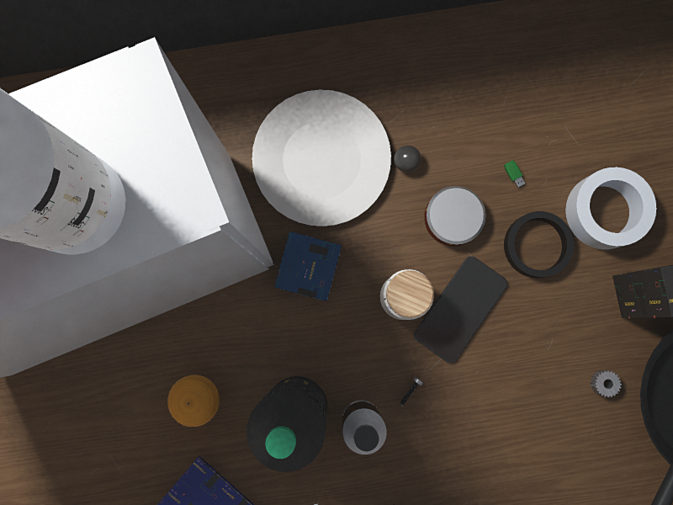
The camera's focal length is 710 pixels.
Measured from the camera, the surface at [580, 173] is 1058 millimeters away.
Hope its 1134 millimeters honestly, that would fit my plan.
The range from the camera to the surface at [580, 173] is 1058 millimeters.
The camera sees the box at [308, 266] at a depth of 1017 millimeters.
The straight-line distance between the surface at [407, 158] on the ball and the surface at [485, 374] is 331 millimeters.
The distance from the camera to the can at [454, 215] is 1017 millimeters.
